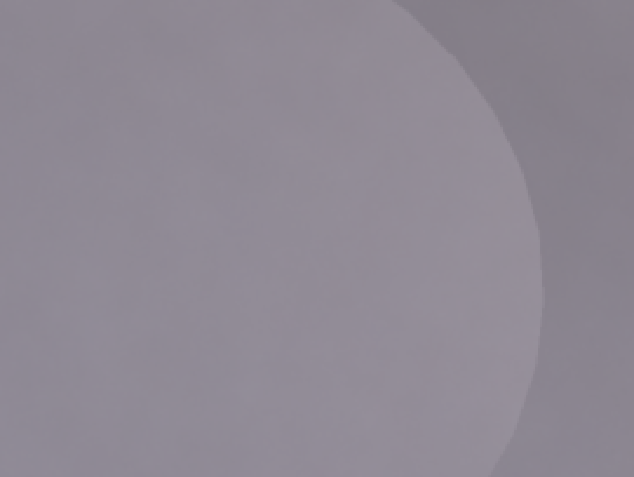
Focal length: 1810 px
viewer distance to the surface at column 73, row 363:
11.8 inches
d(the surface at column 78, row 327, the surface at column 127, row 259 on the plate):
0.6 inches
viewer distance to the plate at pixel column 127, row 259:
12.2 inches
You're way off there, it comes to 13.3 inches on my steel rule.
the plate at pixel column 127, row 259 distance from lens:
13.3 inches
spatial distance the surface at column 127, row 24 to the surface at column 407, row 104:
2.3 inches
